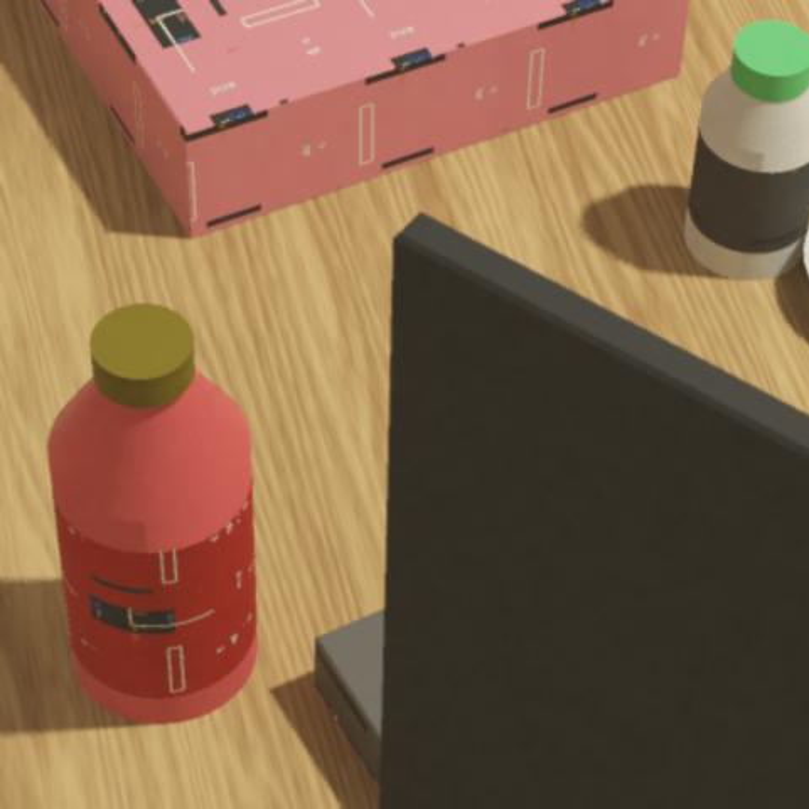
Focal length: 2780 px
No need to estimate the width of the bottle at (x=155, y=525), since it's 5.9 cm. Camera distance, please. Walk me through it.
Actual size = 5.9 cm, as given
Endpoints: (56, 518), (251, 509)
Size in the image = sqrt((251 - 56)**2 + (518 - 509)**2) = 195 px
Distance from the camera = focal length * actual size / size in the image = 2780 * 5.9 / 195 = 84.1 cm
